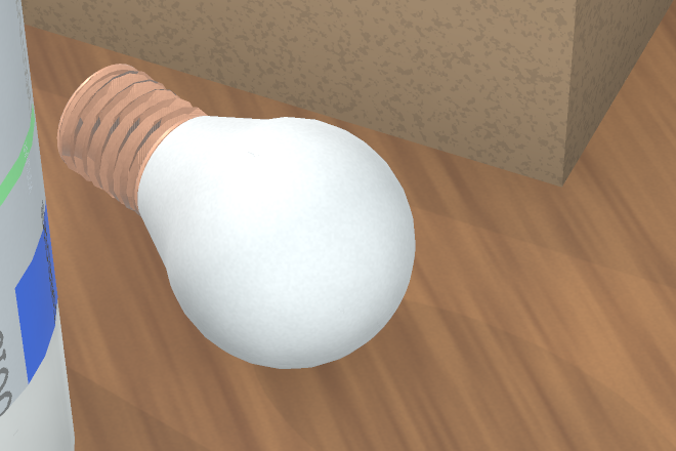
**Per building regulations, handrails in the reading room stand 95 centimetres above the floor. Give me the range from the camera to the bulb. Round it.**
Around 45 centimetres.

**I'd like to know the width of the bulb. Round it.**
Around 4 centimetres.

